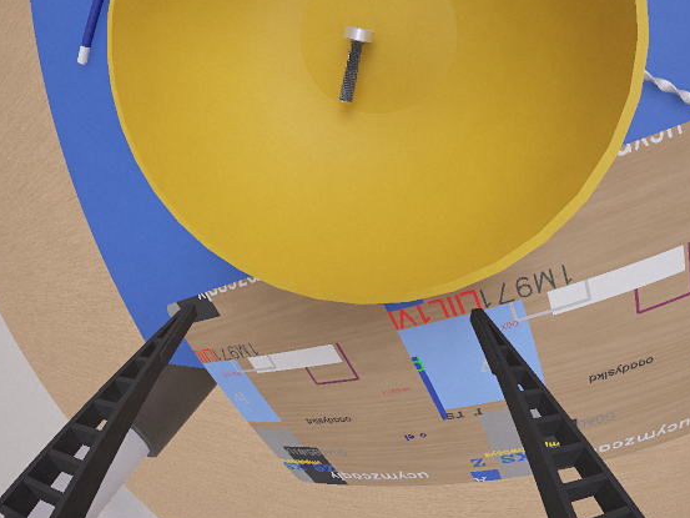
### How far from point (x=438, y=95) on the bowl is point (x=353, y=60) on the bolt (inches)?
About 1.4 inches

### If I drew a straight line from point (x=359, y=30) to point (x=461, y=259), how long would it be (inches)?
About 3.5 inches

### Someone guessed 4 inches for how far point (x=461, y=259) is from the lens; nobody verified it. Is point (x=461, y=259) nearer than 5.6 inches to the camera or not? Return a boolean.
True

